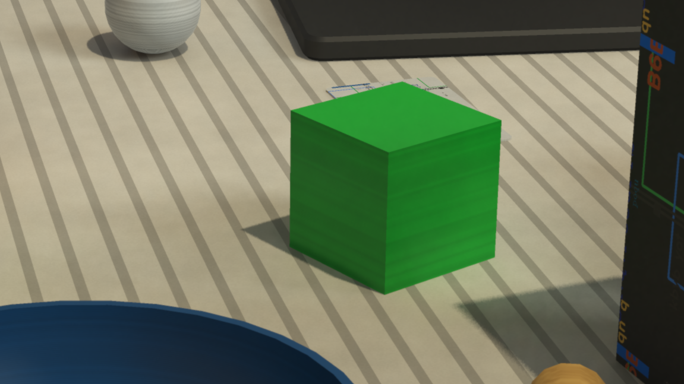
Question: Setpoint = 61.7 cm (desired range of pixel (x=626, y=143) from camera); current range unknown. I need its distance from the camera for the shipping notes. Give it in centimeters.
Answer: approximately 86.1 cm

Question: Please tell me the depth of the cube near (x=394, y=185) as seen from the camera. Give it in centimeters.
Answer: approximately 70.1 cm

